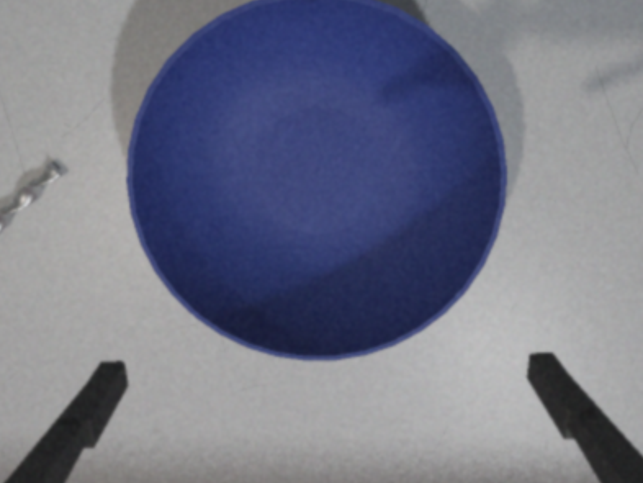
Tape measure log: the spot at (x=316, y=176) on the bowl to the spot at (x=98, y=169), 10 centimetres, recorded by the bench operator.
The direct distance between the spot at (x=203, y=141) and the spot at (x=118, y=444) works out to 17.6 centimetres.
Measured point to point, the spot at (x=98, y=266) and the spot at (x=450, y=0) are 20.1 centimetres apart.
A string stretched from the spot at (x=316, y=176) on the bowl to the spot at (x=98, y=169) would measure 10 centimetres.
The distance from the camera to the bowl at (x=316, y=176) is 22.8 centimetres.
